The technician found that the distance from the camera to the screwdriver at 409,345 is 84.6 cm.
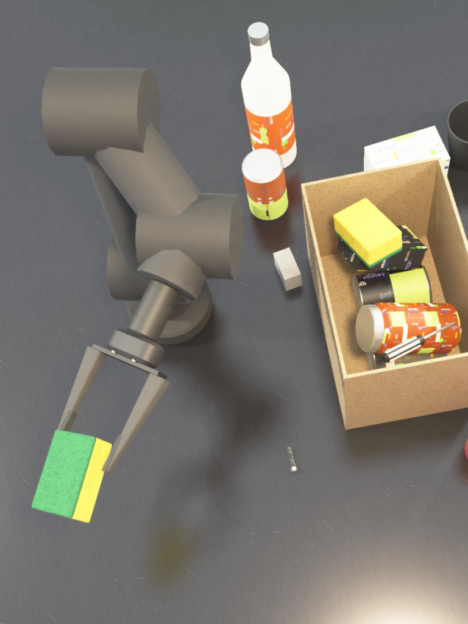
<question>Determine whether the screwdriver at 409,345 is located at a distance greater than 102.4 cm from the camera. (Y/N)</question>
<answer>N.</answer>
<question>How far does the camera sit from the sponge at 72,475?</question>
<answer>72.4 cm.</answer>
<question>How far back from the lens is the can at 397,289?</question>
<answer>95.4 cm.</answer>
